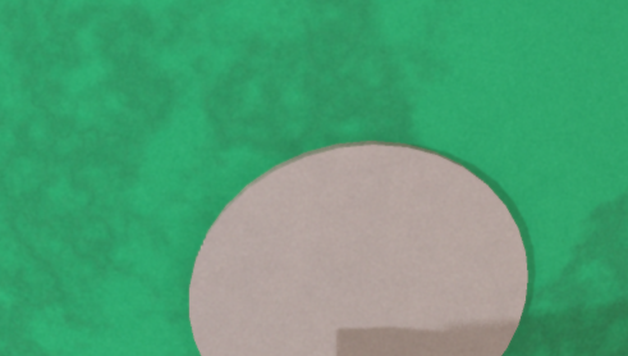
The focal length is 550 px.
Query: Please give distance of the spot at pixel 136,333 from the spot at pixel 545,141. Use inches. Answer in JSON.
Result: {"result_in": 5.3}
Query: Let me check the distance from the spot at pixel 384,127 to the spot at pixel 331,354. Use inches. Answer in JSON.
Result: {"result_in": 2.8}
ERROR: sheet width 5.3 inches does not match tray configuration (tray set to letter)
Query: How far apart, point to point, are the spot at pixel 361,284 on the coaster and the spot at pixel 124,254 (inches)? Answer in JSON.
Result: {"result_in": 2.7}
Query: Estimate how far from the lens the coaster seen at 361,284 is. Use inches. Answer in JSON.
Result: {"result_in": 6.1}
